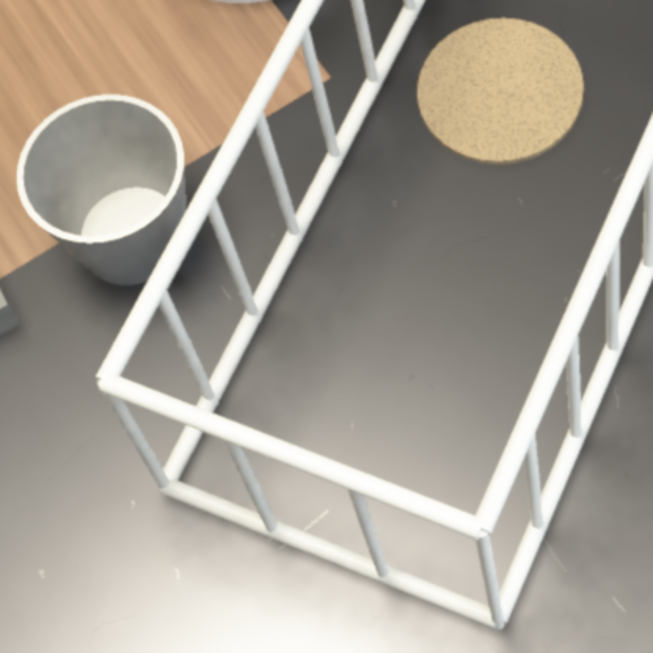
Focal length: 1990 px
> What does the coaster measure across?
Width-wise, the coaster comes in at 9 cm.
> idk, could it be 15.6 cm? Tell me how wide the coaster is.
The span of the coaster from edge to edge is 9 cm.
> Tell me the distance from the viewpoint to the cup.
The distance from the camera to the cup is 106.8 cm.
